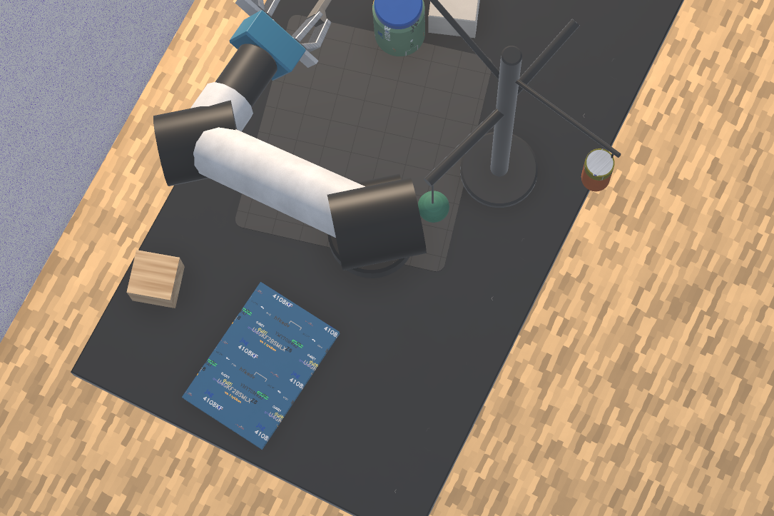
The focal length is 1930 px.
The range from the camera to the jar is 252 centimeters.
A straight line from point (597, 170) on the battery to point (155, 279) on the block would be 66 centimeters long.
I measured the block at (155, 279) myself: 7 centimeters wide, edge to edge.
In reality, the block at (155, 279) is 7 centimeters wide.
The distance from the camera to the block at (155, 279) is 267 centimeters.
